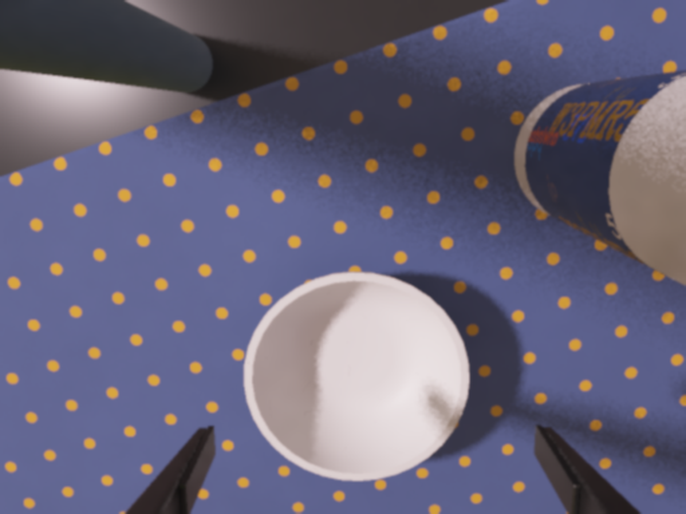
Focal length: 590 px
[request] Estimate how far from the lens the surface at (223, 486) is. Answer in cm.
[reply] 27.2 centimetres
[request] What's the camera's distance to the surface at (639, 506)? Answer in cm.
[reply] 27 centimetres
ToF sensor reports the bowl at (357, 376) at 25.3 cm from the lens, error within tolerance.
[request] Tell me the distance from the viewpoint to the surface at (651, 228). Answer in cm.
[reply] 13.2 centimetres
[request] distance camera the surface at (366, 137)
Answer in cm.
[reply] 23.4 centimetres
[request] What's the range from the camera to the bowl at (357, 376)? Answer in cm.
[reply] 25.3 centimetres
